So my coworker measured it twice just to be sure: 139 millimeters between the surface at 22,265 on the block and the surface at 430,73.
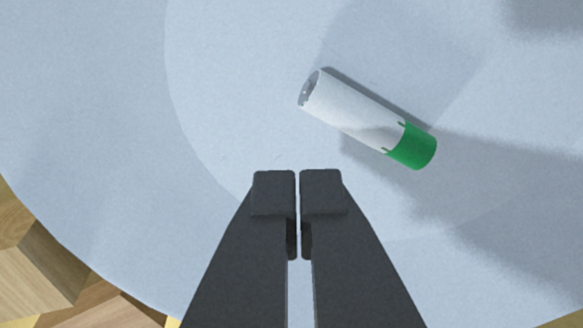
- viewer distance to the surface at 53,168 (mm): 125
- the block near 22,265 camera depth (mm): 130
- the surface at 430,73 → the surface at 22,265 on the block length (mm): 139
